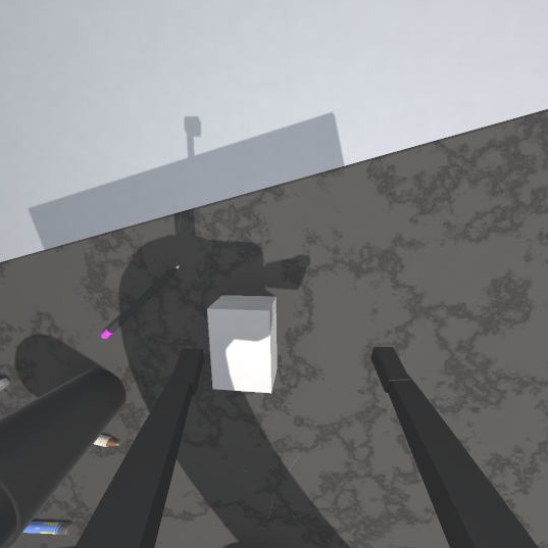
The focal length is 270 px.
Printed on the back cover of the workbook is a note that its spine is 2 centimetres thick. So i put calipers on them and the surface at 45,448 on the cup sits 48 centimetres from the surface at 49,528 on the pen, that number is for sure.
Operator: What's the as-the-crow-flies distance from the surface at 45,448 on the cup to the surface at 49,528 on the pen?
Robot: 48 centimetres.
